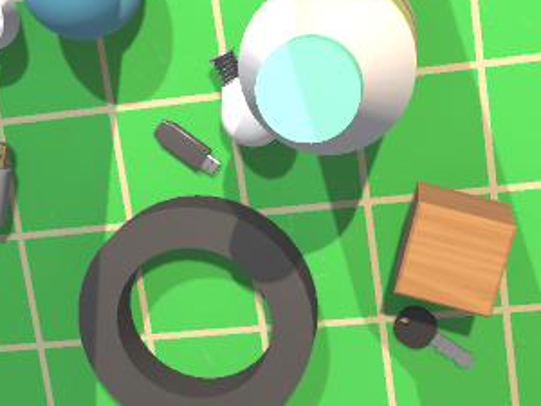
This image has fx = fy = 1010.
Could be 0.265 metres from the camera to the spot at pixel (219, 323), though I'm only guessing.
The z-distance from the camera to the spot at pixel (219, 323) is 0.51 metres.
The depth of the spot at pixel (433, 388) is 0.502 metres.
